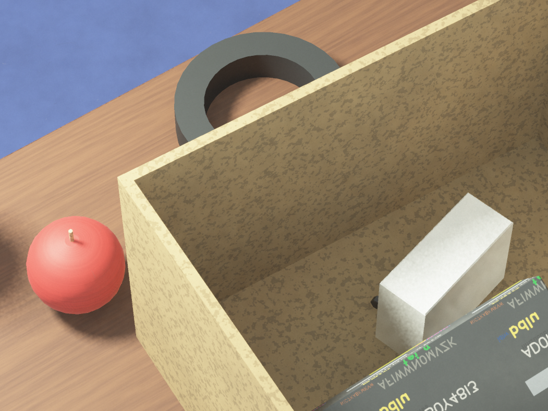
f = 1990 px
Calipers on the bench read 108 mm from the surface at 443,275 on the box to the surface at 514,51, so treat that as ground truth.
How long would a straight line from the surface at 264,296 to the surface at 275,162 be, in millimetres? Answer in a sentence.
I get 90 mm.
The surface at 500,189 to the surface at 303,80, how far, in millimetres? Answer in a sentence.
It comes to 112 mm.
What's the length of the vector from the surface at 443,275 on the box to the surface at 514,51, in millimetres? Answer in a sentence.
The stated value is 108 mm.
